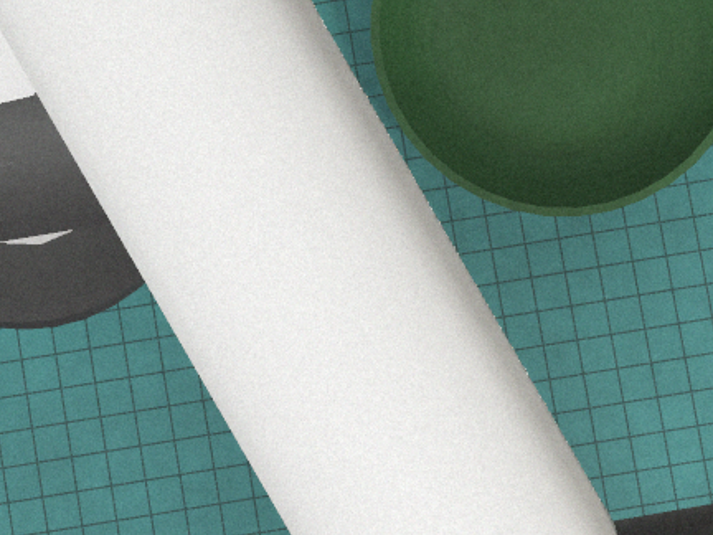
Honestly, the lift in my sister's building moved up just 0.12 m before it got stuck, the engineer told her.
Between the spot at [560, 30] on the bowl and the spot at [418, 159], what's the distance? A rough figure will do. Somewhere around 0.07 m.
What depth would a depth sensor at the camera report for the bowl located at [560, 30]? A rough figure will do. Looks like 1.06 m.
